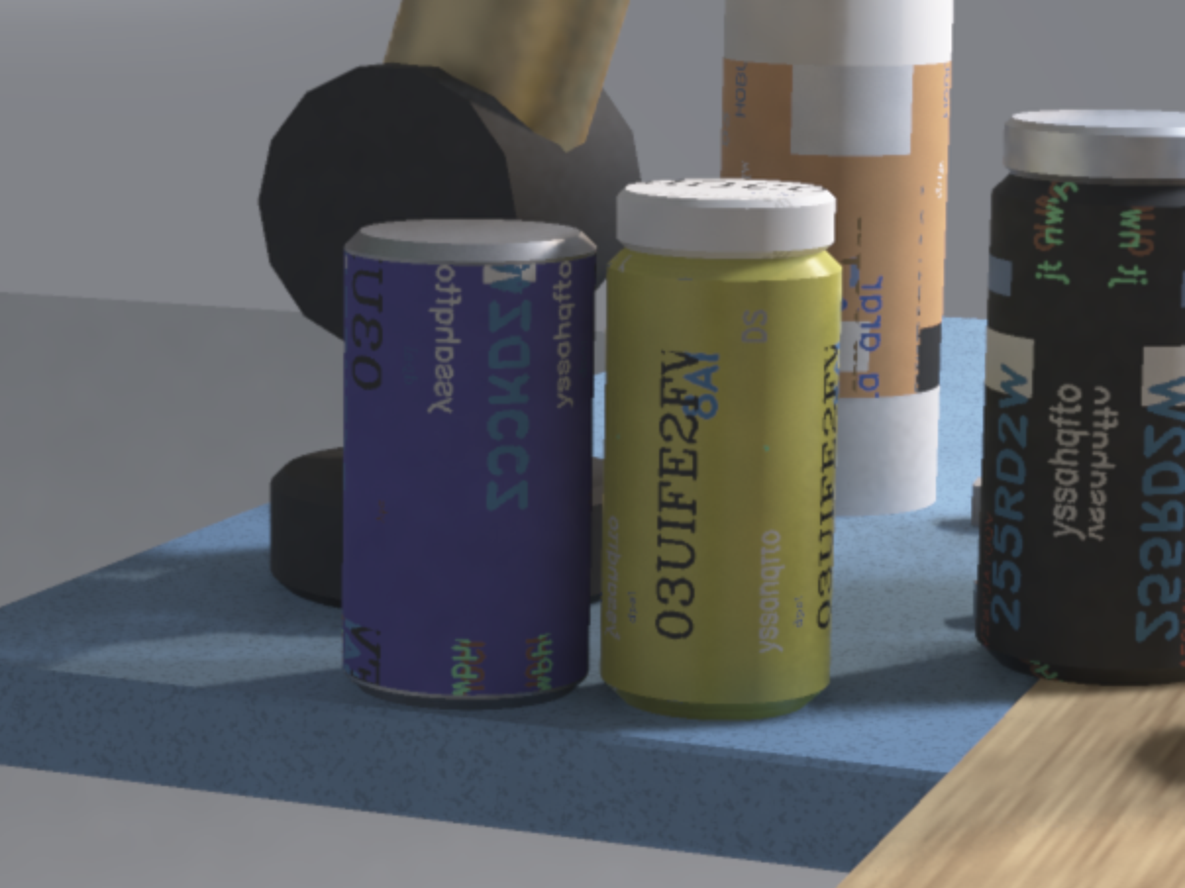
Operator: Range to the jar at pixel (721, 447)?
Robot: 903 mm
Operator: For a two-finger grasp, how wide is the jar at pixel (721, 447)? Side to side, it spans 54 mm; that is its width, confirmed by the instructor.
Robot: 54 mm
